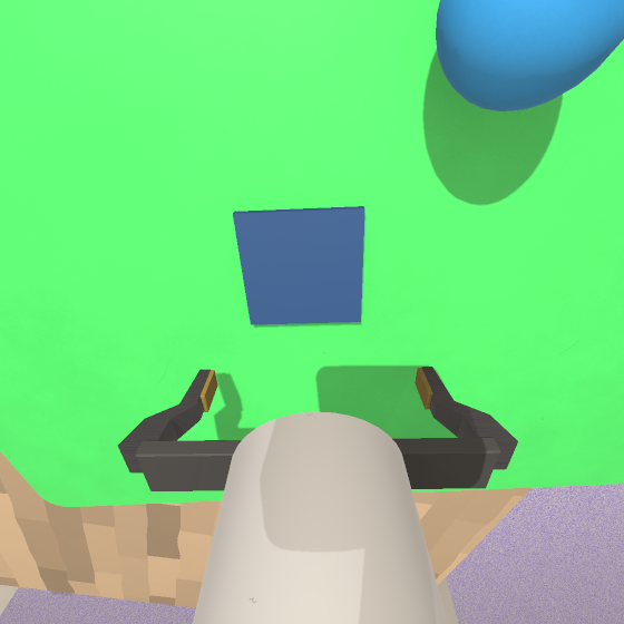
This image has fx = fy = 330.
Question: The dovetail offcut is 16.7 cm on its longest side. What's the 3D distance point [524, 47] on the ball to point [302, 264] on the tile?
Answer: 8.7 cm

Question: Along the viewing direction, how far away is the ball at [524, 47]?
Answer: 6.9 cm

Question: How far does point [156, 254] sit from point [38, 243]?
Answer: 4.7 cm

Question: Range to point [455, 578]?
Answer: 184.7 cm

